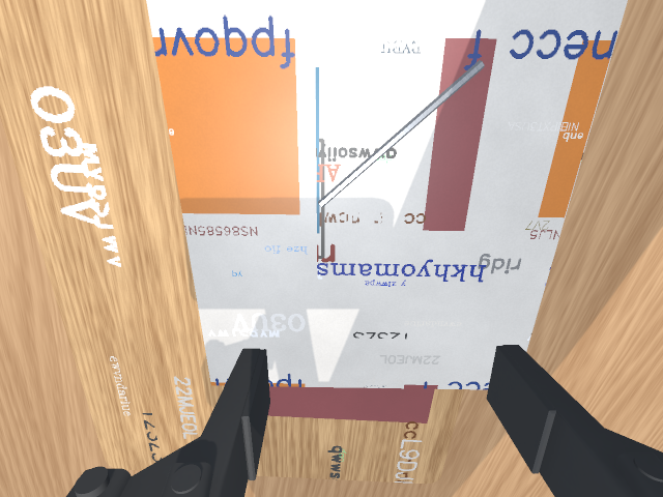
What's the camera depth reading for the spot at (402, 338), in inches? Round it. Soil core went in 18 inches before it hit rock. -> 6 inches.
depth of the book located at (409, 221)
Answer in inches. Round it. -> 6 inches.
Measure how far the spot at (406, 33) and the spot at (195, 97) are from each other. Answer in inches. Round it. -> 3 inches.
